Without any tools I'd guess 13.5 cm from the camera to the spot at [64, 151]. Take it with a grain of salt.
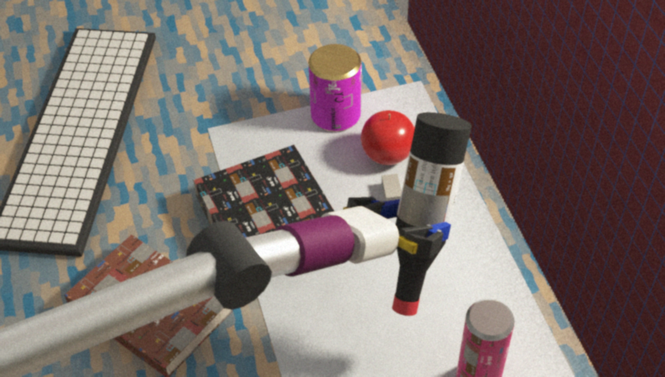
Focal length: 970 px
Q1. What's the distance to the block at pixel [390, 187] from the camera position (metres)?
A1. about 1.313m

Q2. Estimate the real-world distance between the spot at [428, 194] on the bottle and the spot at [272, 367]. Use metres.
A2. about 0.297m

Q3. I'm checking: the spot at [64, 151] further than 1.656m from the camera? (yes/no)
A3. no

